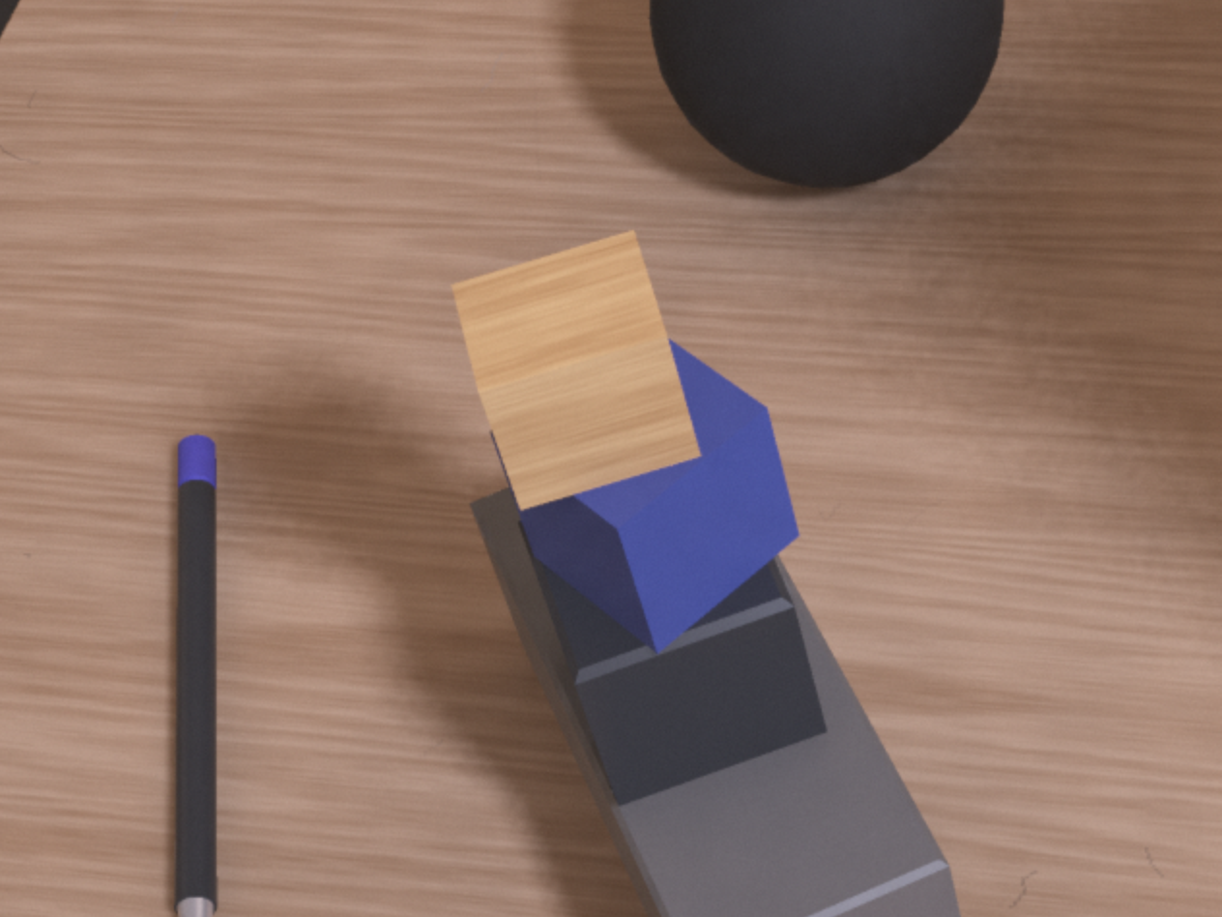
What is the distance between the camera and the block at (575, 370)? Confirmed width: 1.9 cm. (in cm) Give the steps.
True size = 1.9 cm (from the question)
Opposite edges: (482, 398), (667, 342)
Apparent size = √((667 − 482)² + (398 − 342)²) = 193 px
Focal length ≈ 3130 px
Distance = focal length × true size ÷ apparent size = 3130 × 1.9 ÷ 193 = 30.8 cm
